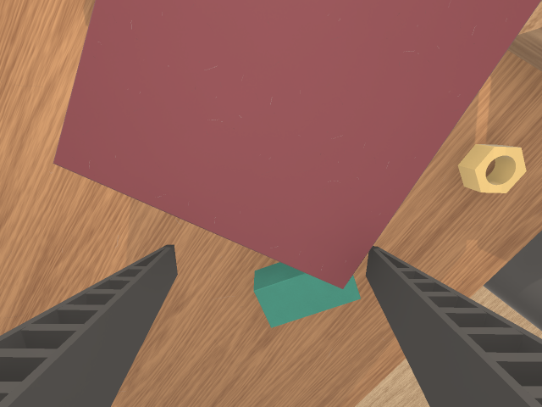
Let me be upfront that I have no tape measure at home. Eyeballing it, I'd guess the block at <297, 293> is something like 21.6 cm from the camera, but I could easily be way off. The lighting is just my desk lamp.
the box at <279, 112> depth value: 10.9 cm
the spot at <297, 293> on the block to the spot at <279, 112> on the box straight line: 13.7 cm
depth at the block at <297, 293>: 19.7 cm
